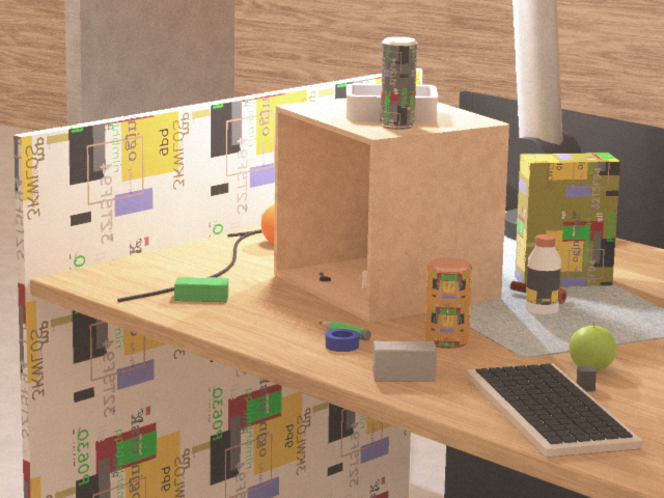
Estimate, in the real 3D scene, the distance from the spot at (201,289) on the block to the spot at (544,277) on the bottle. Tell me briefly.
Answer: Looks like 0.53 metres.
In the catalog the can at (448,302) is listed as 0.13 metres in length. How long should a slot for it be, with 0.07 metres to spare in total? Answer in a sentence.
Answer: Going by the figure you gave, it's 0.2 metres.
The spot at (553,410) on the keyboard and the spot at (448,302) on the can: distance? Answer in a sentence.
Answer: It comes to 0.32 metres.
